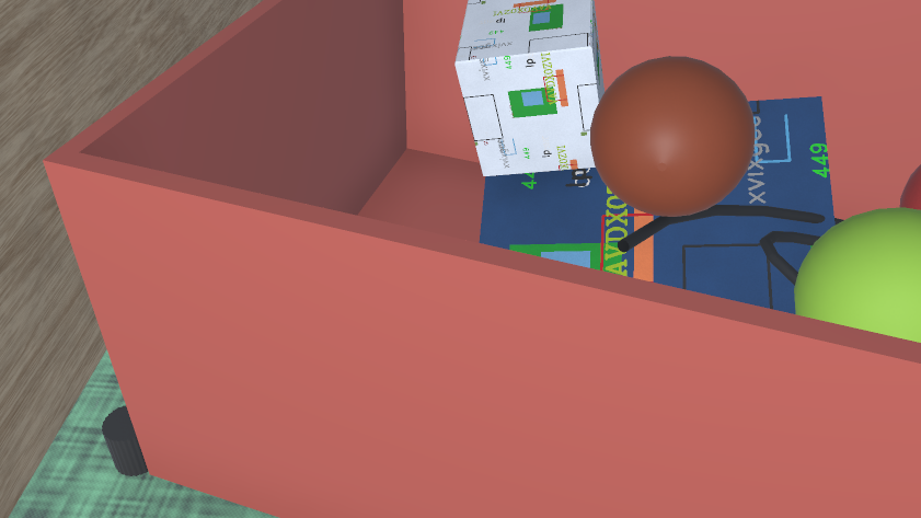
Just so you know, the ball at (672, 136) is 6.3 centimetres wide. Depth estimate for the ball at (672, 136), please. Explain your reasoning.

Physical size: about 6.3 cm (as stated)
Edges: (590, 136), (753, 136)
Apparent size = 753 - 590 = 163 px
Focal length: about 830 px
Depth = focal length * physical size / apparent size = 830 * 6.3 / 163 = 32.1 cm
